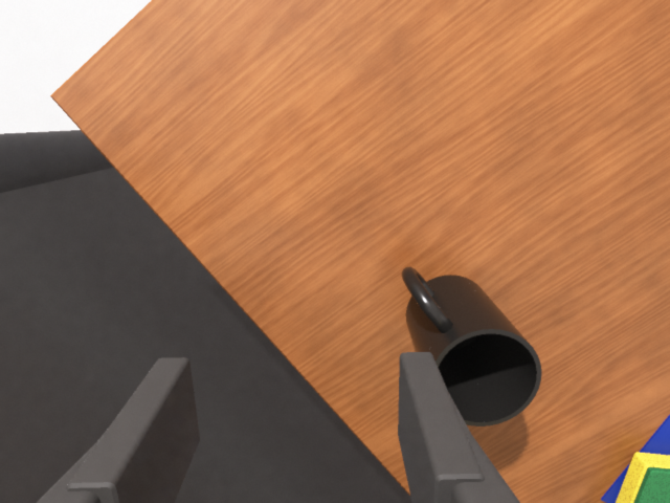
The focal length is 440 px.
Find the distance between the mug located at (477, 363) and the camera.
~13.4 inches
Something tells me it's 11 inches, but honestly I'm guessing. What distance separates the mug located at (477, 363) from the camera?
~13.4 inches
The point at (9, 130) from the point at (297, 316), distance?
~34.5 inches
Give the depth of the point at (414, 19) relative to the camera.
~11.9 inches
